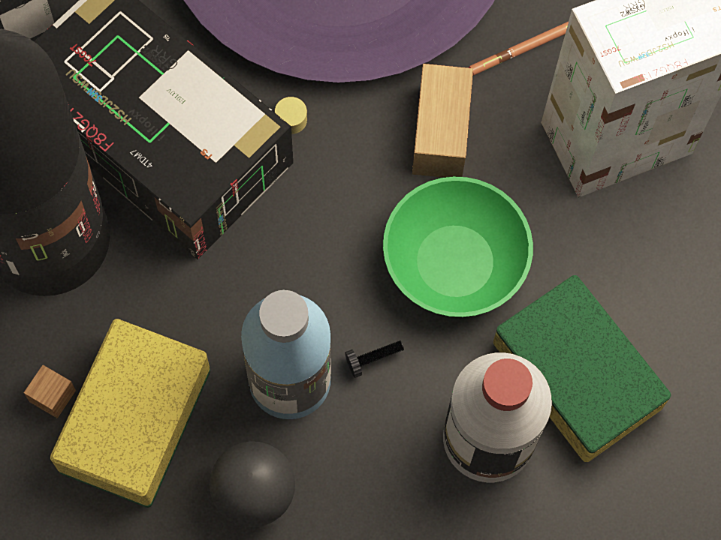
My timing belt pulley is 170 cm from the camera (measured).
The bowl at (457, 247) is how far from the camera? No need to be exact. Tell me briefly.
120 cm from the camera.

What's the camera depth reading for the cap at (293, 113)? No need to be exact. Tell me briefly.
The depth is 122 cm.

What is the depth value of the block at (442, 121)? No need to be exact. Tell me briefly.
That's 120 cm.

